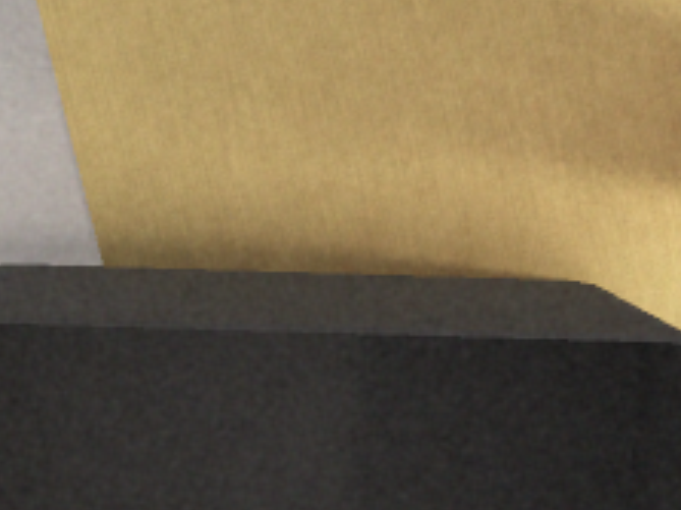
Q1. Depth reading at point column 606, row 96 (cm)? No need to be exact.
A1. Maybe 46 centimetres.

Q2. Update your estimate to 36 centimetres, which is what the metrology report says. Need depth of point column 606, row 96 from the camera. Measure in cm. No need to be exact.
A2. It's 36 centimetres.

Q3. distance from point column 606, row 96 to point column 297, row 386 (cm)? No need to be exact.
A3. 11 centimetres

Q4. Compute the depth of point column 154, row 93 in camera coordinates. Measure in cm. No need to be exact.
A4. It's 34 centimetres away.

